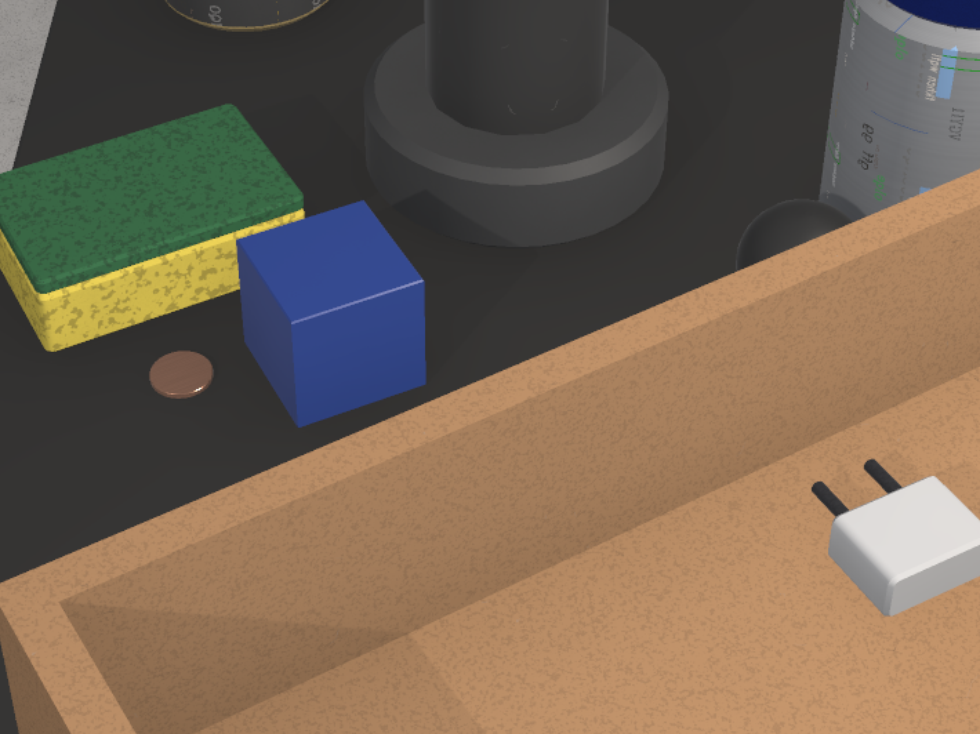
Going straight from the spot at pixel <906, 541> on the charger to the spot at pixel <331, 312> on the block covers 18 cm.
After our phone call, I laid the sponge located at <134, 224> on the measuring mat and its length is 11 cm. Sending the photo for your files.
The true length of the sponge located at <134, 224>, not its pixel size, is 11 cm.
